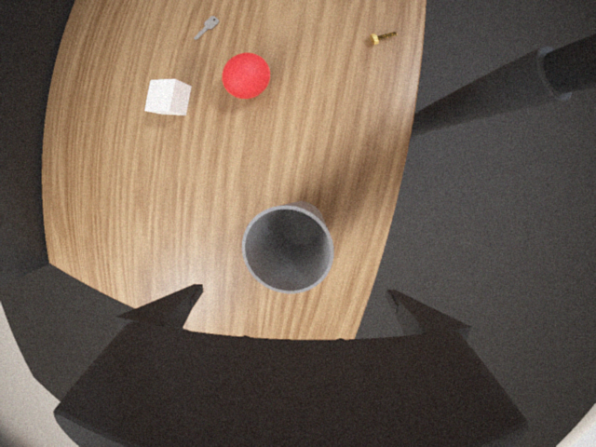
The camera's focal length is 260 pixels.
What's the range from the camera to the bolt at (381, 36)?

I'd say 256 mm.

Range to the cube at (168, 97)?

Around 275 mm.

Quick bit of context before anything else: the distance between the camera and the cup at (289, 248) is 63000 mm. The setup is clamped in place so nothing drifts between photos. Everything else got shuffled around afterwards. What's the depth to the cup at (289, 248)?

About 323 mm, going by the photo. Is 63000 mm a typo?

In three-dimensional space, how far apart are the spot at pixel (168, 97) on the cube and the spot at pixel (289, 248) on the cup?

Just about 244 mm.

